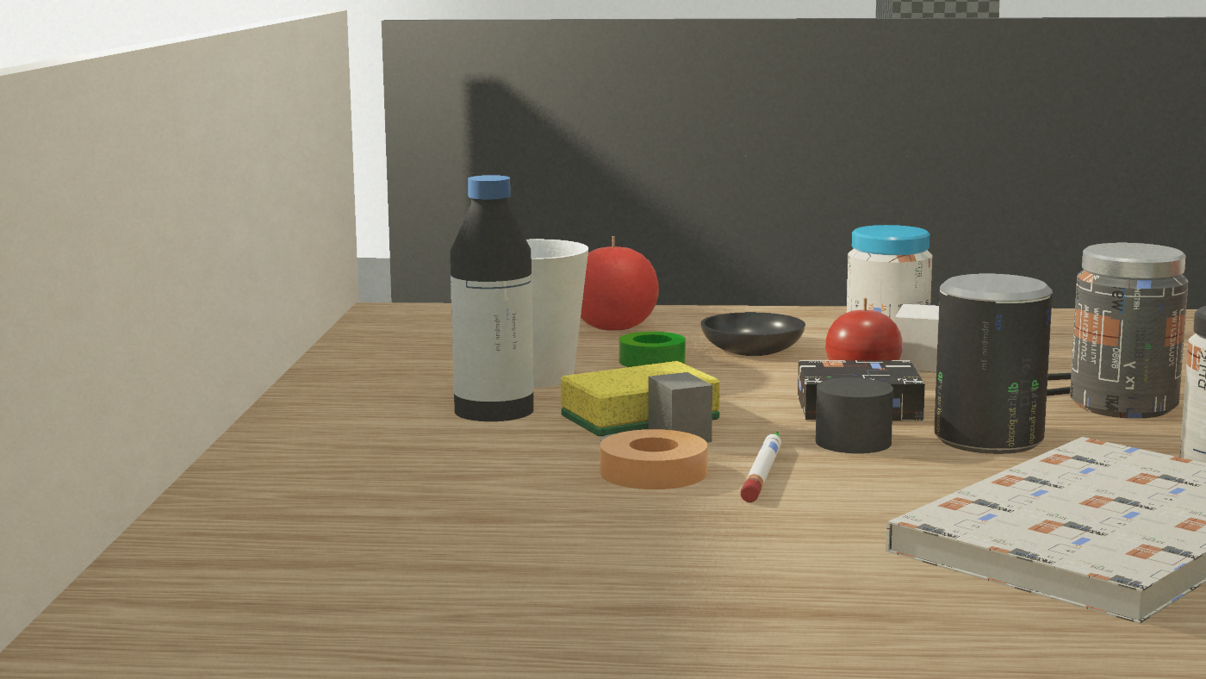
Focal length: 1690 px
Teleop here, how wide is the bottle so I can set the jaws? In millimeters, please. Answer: 57 mm
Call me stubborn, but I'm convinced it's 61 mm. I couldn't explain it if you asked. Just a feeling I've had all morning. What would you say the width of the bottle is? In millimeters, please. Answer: 57 mm
